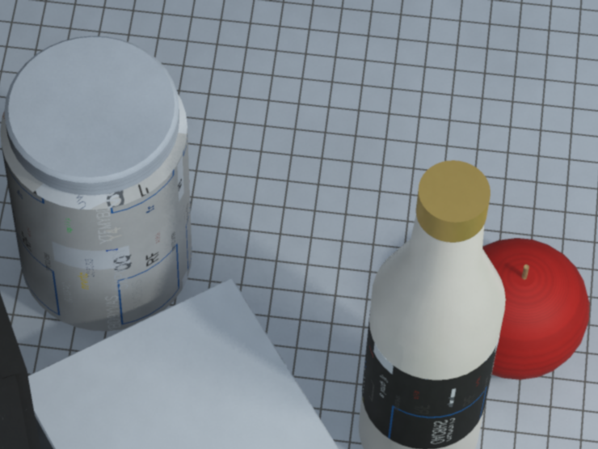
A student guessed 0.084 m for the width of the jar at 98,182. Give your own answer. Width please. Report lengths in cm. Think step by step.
Distance ≈ 115.1 cm
Edge pixels: (9, 193), (188, 173)
Apparent size = √((188 - 9)² + (193 - 173)²) = 180 px
Focal length ≈ 2410 px
True size = distance · apparent size / focal length = 115.1 · 180 / 2410 = 8.6 cm
